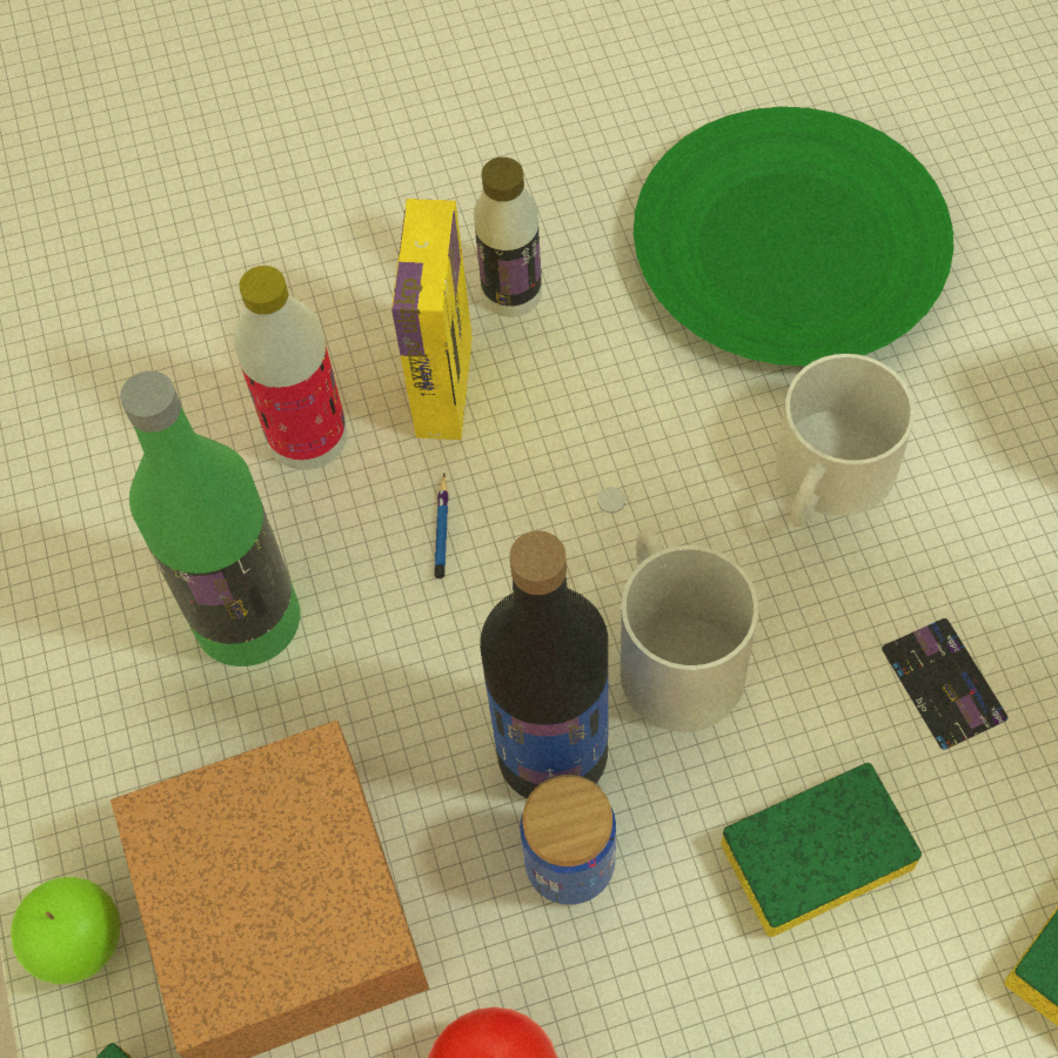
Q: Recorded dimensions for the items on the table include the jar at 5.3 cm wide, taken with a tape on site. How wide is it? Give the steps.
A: Actual size ~ 5.3 cm (your figure)
No estimate is needed, so the answer is 5.3 cm.
